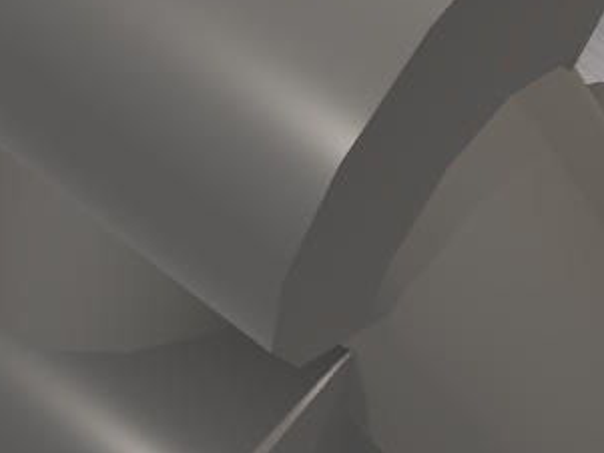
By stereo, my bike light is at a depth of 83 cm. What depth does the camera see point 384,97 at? About 26.1 cm
